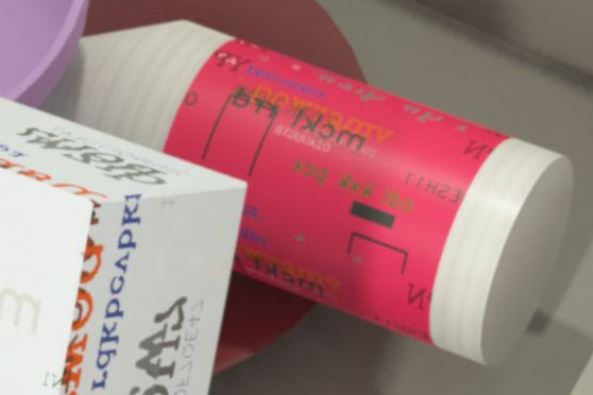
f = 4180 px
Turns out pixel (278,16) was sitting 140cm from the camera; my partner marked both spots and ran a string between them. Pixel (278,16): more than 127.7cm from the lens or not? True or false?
True
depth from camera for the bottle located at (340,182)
128.3cm
